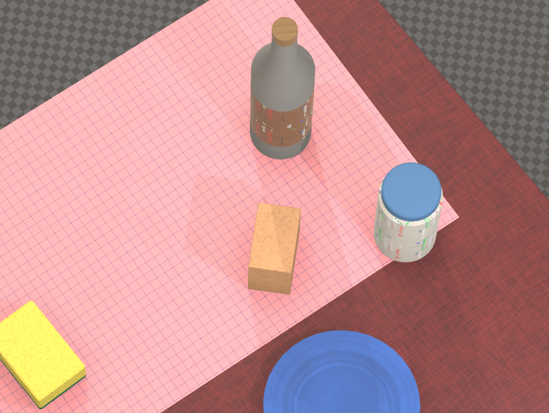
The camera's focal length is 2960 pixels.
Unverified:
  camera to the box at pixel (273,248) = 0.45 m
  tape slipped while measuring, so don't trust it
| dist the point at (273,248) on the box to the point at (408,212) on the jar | 0.17 m |
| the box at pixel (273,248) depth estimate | 3.52 m |
